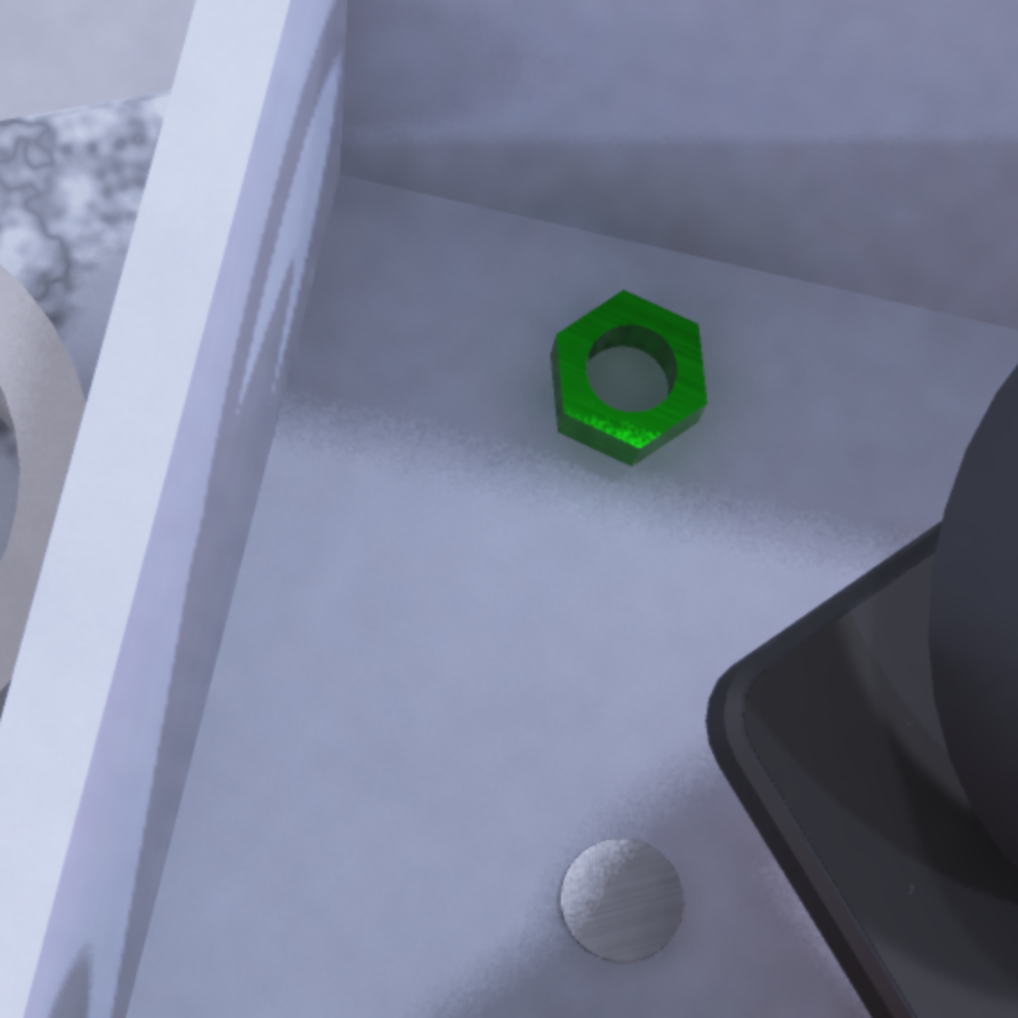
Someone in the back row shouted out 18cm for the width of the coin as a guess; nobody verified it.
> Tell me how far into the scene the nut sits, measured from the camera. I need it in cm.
approximately 54cm
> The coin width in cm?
approximately 2cm
